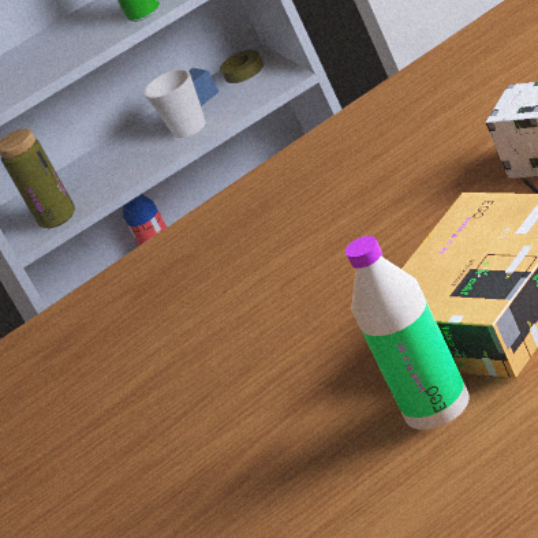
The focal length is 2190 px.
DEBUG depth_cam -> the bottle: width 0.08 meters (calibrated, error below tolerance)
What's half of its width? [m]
0.04 meters
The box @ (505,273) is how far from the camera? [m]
approximately 2.69 meters
